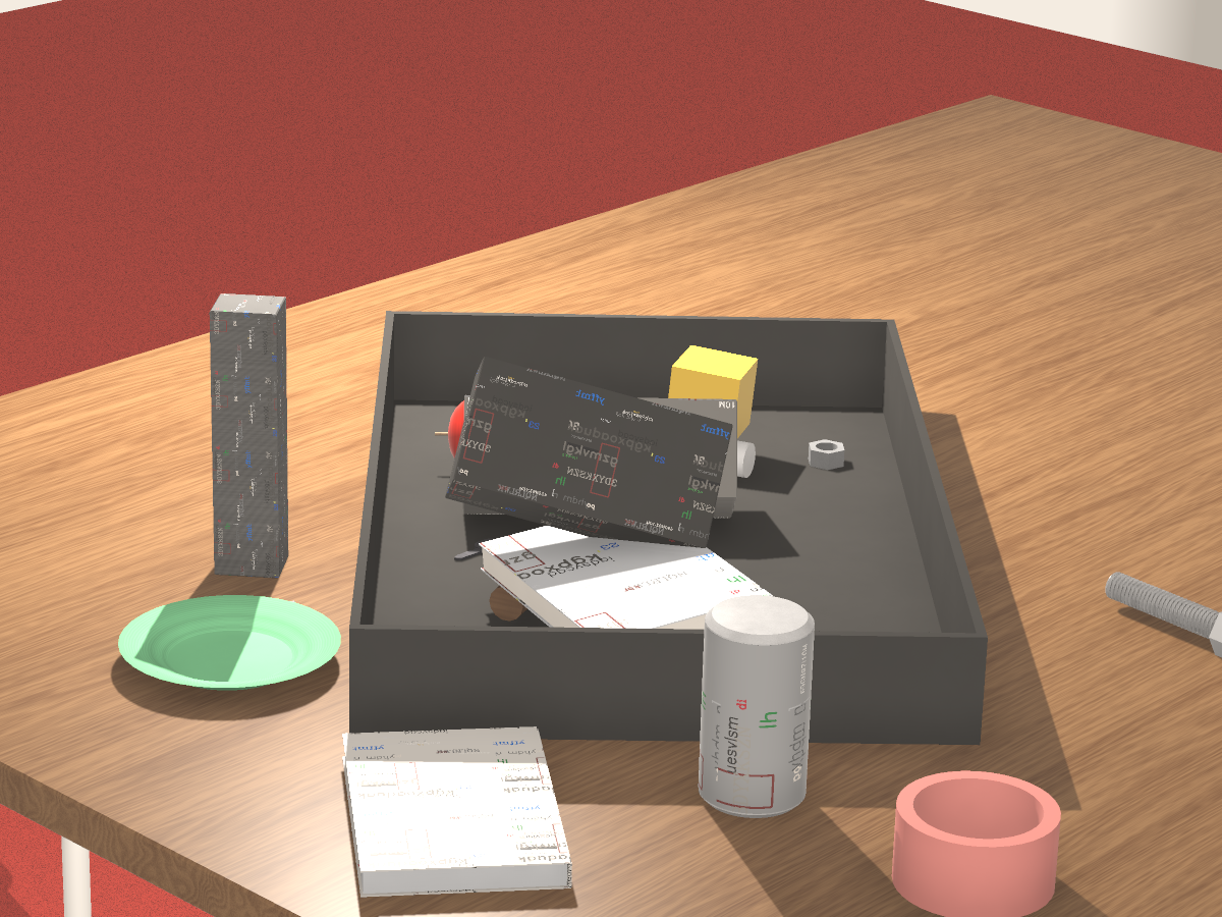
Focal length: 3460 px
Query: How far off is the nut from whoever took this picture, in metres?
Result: 2.62 m
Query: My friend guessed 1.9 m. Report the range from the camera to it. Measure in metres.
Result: 2.62 m
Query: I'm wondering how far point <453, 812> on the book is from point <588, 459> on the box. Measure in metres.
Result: 0.35 m
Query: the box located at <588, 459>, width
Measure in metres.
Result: 0.1 m
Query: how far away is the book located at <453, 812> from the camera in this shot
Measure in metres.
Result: 2.06 m
